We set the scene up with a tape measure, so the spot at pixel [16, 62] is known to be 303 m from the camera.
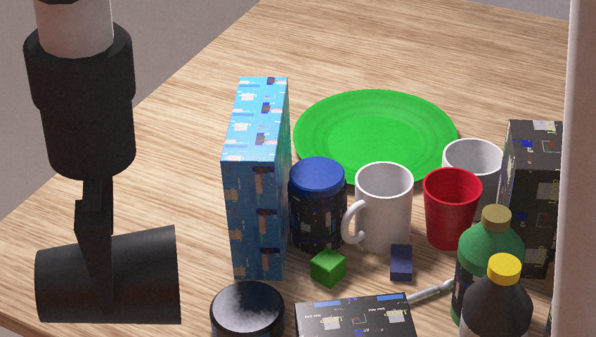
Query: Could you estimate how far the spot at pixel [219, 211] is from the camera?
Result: 108.9 cm, roughly.
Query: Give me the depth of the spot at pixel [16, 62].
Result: Roughly 303 cm. The 303 m figure must have the wrong number or unit.
